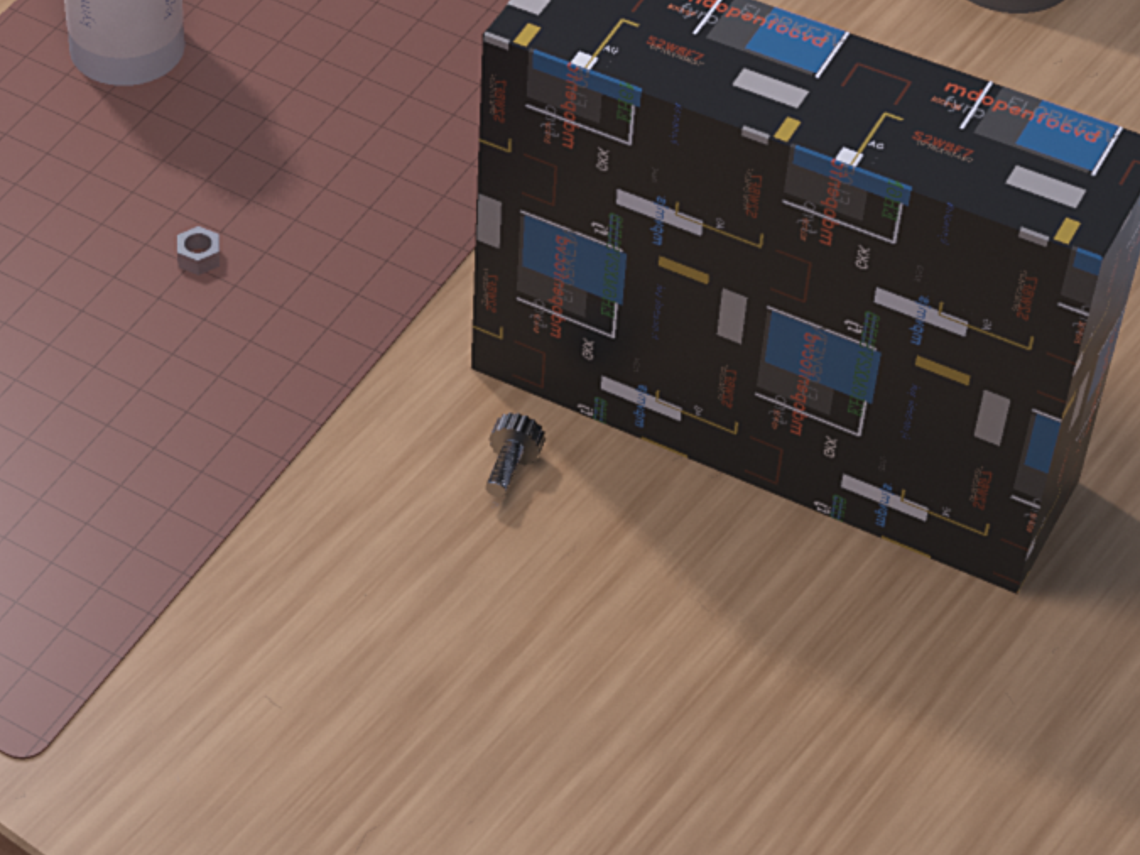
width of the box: 8.7 in.
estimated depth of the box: 38.7 in.
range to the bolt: 42.3 in.
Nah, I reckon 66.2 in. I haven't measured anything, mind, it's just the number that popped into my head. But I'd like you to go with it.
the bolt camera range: 42.3 in.
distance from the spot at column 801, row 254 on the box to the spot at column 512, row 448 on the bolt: 5.6 in.
